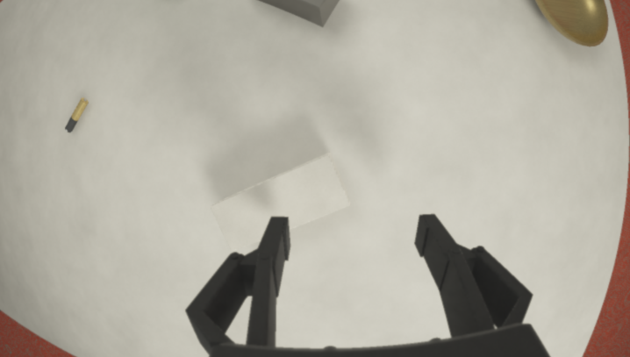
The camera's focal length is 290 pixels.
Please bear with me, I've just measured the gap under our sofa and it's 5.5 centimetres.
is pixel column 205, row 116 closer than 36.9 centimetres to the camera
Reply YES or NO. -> YES
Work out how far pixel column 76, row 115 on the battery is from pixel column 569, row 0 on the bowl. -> Estimated: 54.6 centimetres.
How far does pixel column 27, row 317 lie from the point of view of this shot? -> It's about 32 centimetres away.
